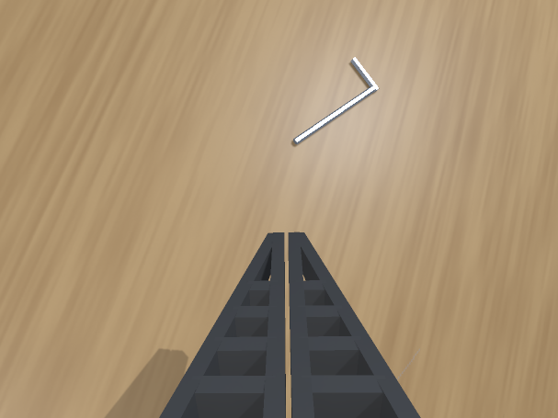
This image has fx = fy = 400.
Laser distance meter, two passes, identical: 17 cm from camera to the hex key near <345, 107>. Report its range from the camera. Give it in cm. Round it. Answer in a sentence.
The distance from the camera to the hex key near <345, 107> is 17 cm.
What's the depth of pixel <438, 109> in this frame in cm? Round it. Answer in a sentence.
The z-distance from the camera to pixel <438, 109> is 18 cm.
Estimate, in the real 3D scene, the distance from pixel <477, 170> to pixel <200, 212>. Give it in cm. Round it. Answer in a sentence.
Between pixel <477, 170> and pixel <200, 212>, the distance is 12 cm.
